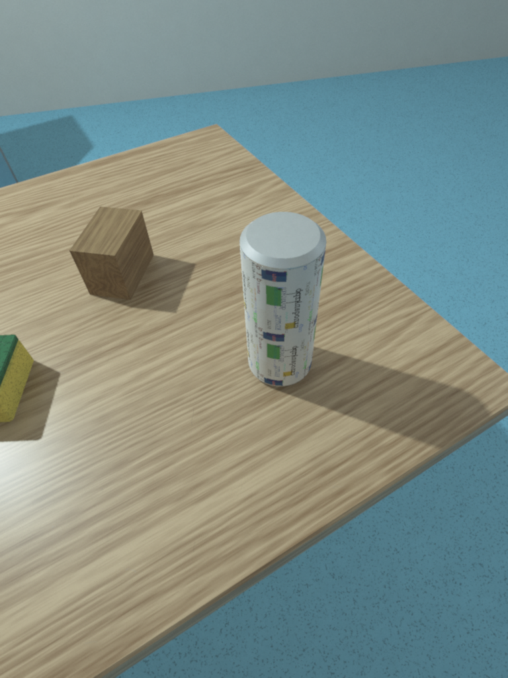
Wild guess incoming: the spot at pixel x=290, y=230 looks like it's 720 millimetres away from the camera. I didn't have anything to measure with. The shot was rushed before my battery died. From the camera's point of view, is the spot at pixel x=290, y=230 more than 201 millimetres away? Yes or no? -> Yes.
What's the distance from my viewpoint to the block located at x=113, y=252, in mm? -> Approx. 378 millimetres.
